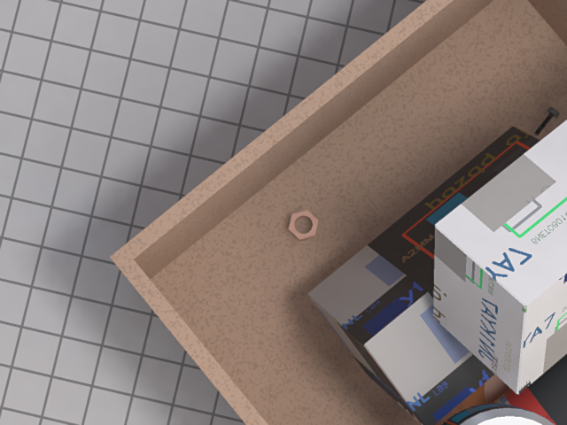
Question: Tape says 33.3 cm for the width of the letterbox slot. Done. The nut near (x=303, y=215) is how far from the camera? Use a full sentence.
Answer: Measured from the camera, the nut near (x=303, y=215) is 124.1 cm away.

